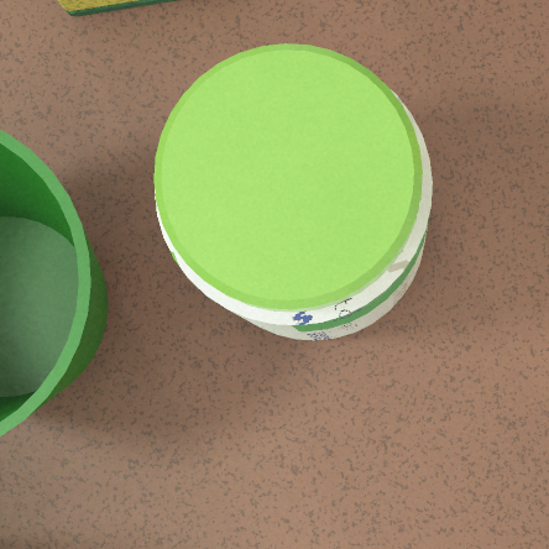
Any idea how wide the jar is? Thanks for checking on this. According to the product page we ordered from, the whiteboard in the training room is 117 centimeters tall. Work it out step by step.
Distance from the camera ~ 35.5 cm
Edges: (156, 158), (428, 221)
Size in pixels = sqrt((428 - 156)**2 + (221 - 158)**2) = 279 px
Focal length ~ 1500 px
Real size = distance from the camera * size in pixels / focal length = 35.5 * 279 / 1500 = 6.6 cm
